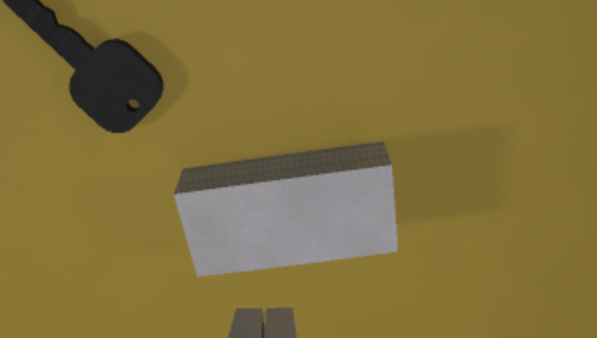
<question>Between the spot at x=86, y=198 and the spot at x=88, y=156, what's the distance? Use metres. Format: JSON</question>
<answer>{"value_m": 0.015}</answer>
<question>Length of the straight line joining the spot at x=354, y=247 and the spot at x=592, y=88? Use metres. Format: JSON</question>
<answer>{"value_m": 0.09}</answer>
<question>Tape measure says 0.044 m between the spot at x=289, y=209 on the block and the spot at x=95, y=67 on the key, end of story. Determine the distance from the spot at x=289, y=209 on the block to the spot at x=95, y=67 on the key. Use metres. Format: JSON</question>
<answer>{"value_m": 0.044}</answer>
